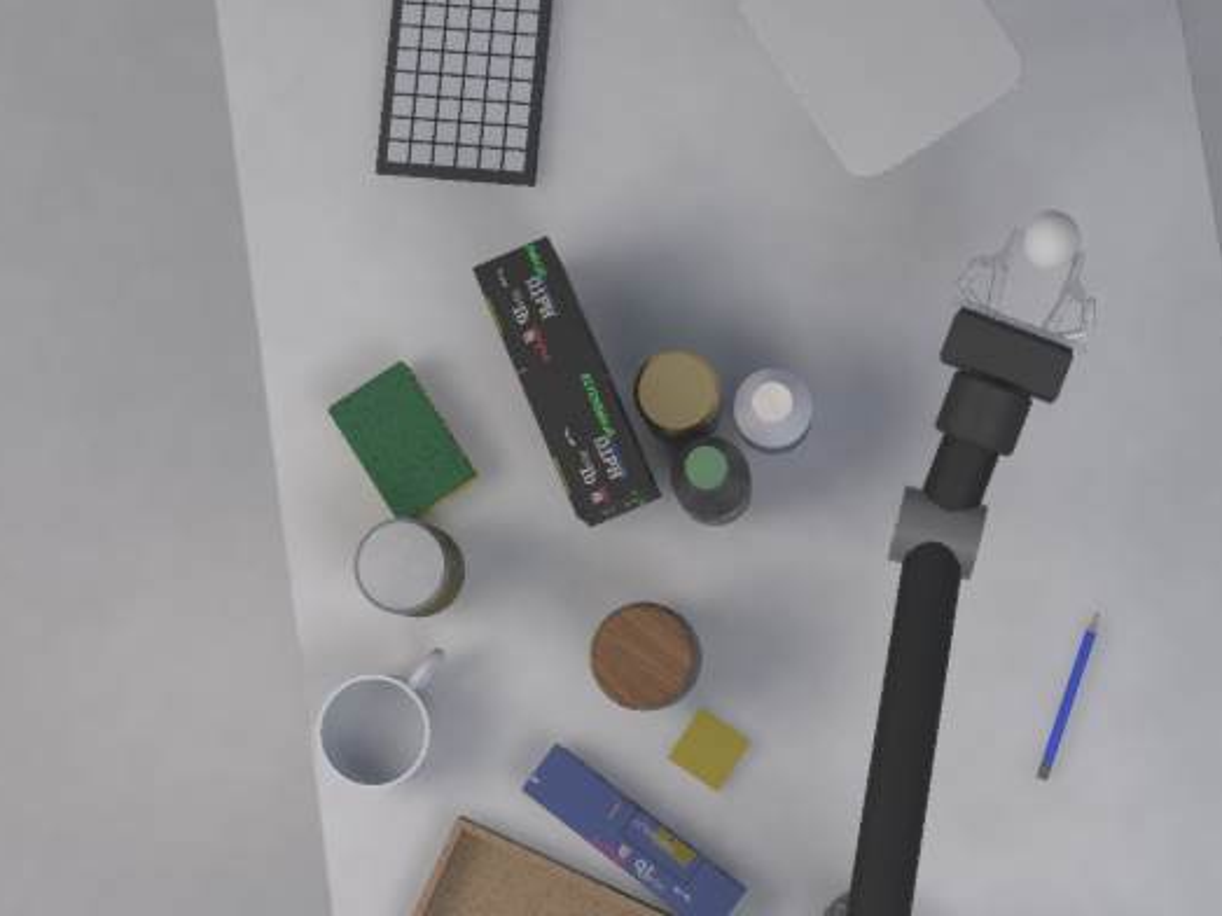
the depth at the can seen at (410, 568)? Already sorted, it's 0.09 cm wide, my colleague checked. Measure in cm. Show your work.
0.09 cm can't be right, so I'll go by the picture.
True size ≈ 8.6 cm
Edges: (356, 566), (463, 566)
Size in pixels = 463 - 356 = 107 px
Focal length ≈ 2860 px
Depth = focal length * true size / size in pixels = 2860 * 8.6 / 107 = 229.9 cm
